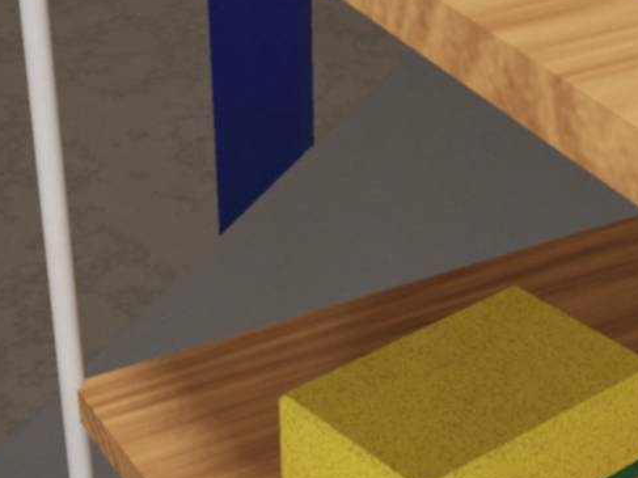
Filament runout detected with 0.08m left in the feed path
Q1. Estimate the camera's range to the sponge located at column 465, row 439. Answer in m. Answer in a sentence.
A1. I'd estimate 0.532m.

